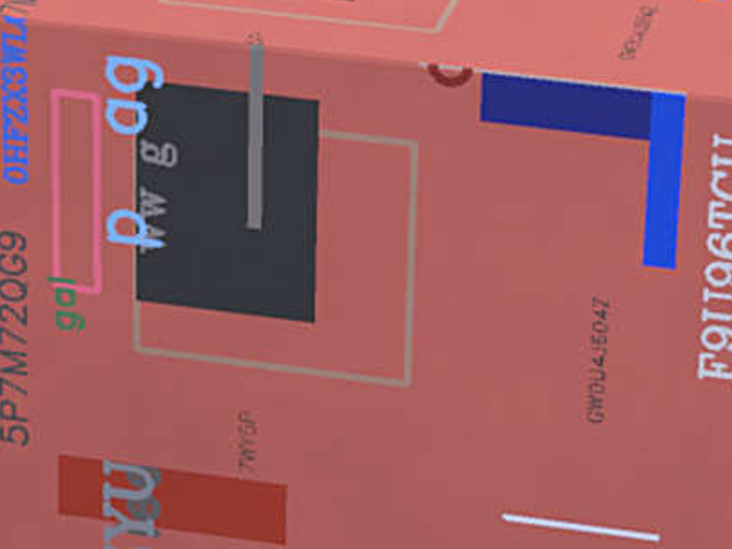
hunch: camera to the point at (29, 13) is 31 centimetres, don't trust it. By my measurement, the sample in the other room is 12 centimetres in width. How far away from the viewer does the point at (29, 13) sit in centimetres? 80 centimetres
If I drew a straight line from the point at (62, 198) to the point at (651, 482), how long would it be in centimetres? 12.5 centimetres
